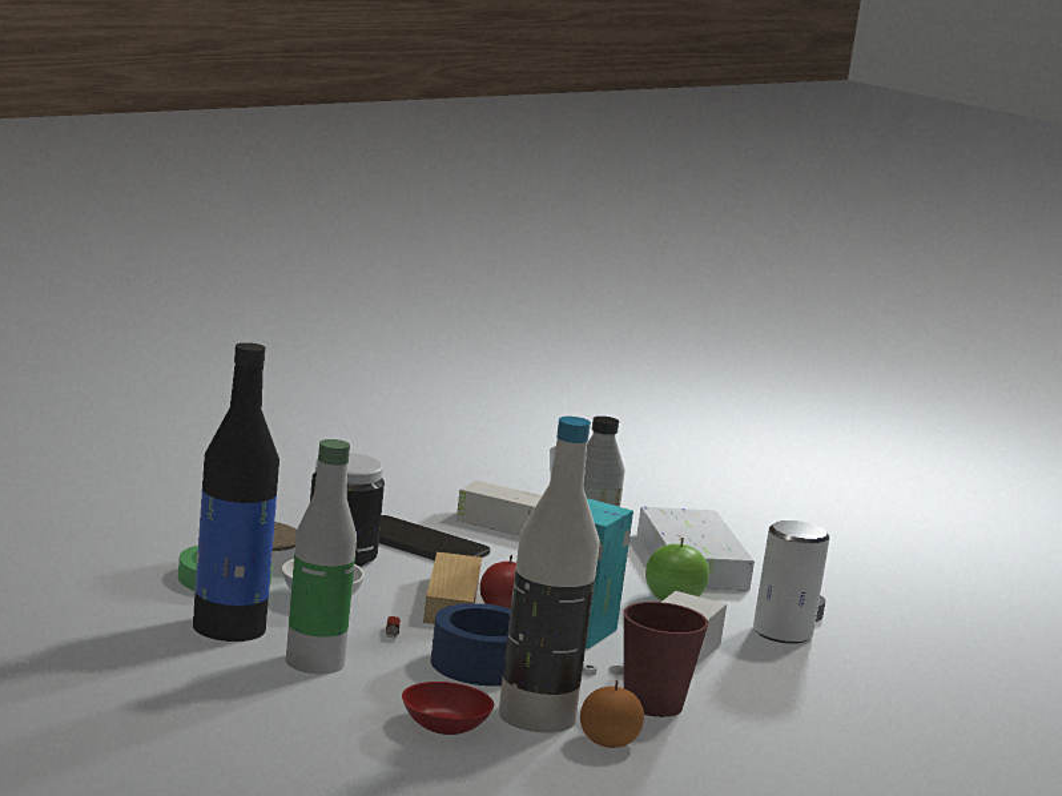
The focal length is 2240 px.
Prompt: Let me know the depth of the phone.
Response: 2.62 metres

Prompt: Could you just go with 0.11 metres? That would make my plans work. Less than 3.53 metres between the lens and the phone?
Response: yes

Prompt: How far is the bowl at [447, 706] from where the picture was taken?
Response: 2.17 metres

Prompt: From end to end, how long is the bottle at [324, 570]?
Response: 0.24 metres

